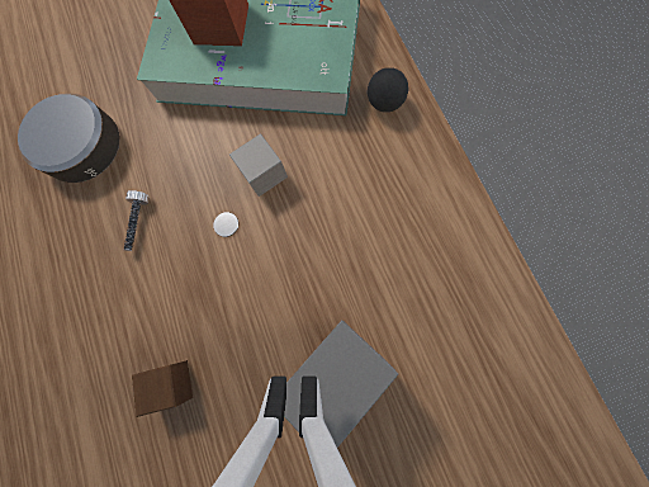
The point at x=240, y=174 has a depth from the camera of 13.2 in.
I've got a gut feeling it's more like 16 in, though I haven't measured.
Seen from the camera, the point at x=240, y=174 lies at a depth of 13.2 in.
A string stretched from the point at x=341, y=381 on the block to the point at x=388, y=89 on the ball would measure 10 in.
